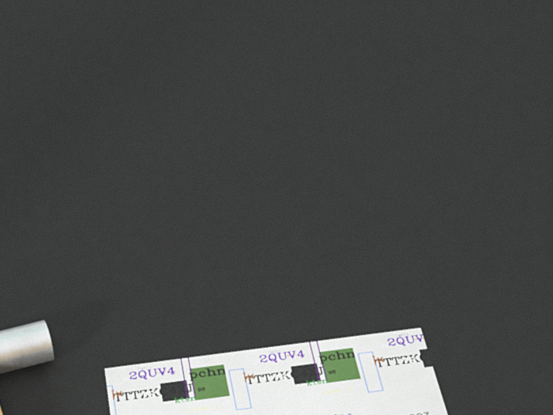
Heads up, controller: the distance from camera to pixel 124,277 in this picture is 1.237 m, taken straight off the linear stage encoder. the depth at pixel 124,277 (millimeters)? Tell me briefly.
1237 mm.
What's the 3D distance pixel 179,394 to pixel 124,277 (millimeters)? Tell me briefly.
It comes to 115 mm.
